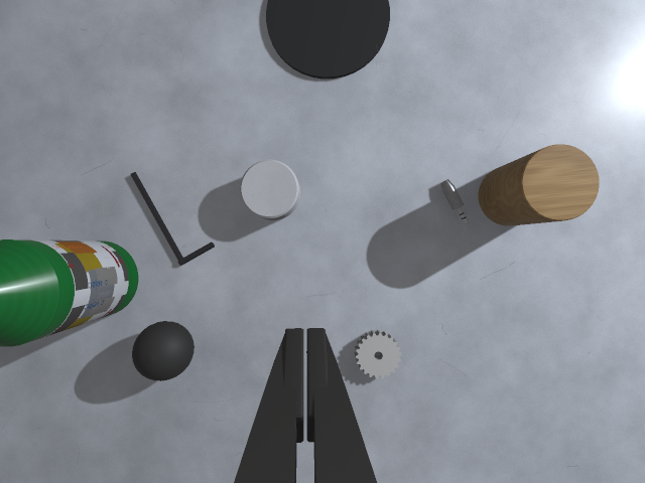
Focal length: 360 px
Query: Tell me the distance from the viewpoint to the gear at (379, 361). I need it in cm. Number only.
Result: 28
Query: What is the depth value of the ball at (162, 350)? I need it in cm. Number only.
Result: 25
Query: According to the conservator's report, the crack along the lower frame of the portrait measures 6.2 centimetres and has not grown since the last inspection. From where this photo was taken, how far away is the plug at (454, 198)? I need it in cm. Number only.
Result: 28.2
